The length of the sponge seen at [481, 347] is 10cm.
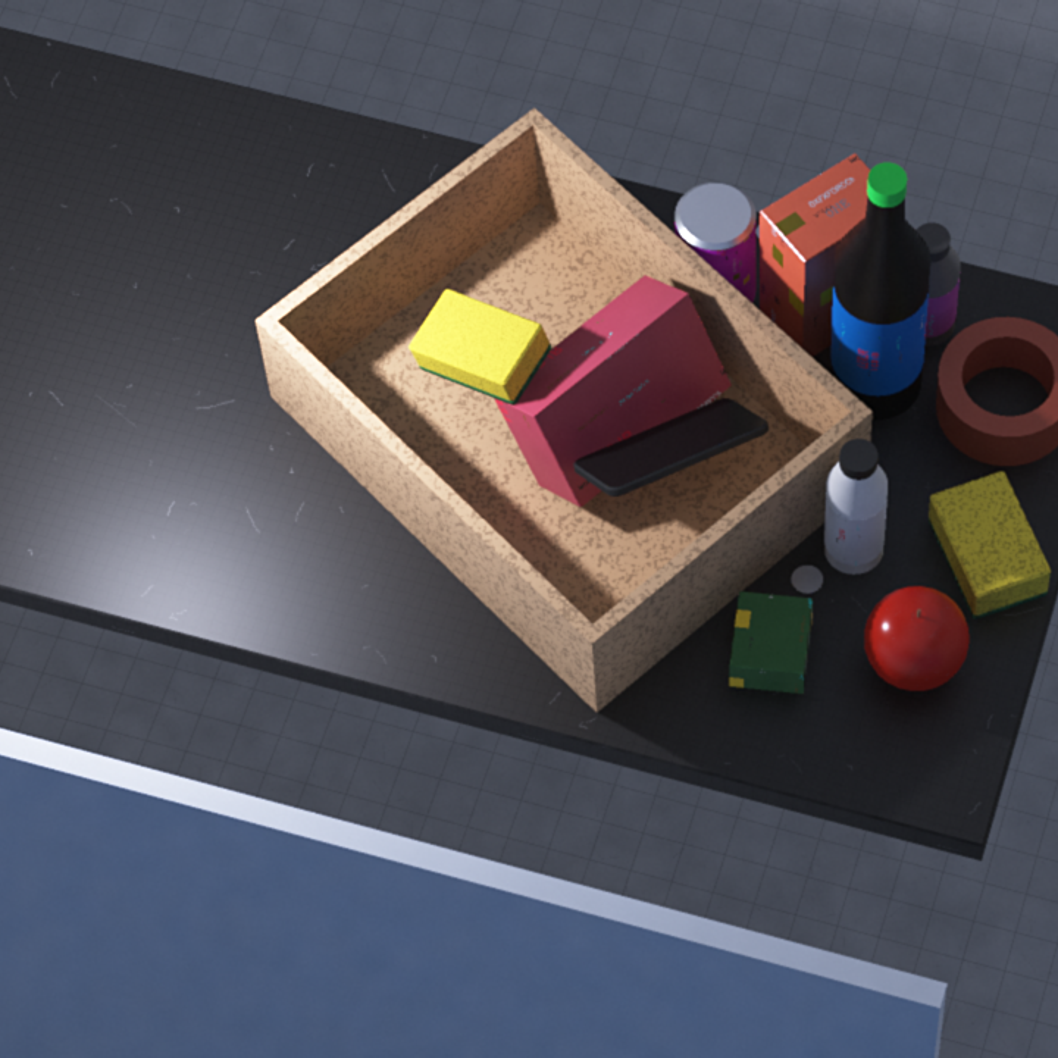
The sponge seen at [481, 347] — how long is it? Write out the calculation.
Real size = 10.0 cm, as given
No estimate is needed, so the answer is 10.0 cm.
